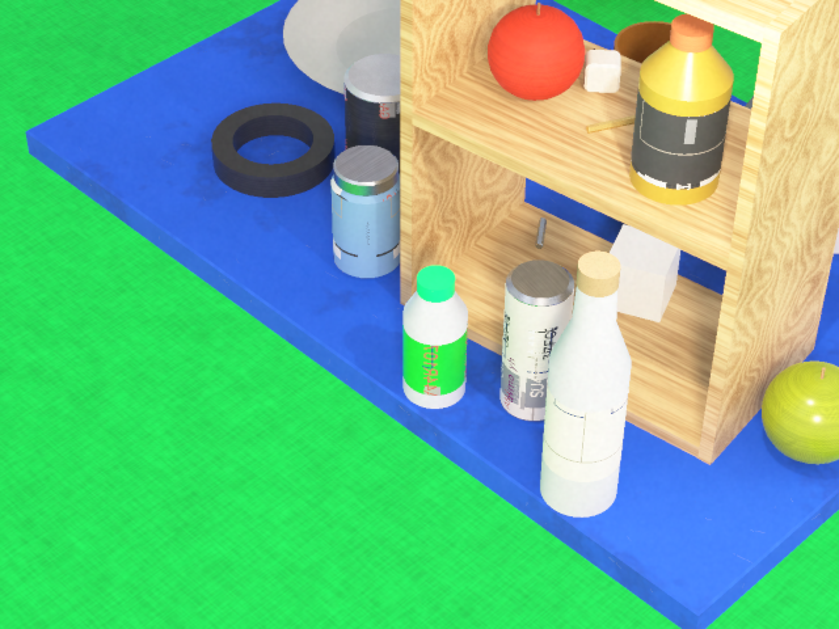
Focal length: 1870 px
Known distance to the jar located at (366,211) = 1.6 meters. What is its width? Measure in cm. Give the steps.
Depth ≈ 160.0 cm (given)
Edges: (332, 212), (400, 212)
Span in pixels = 400 - 332 = 68 px
Real span = depth * span in pixels / focal length = 160.0 * 68 / 1870 = 5.8 cm
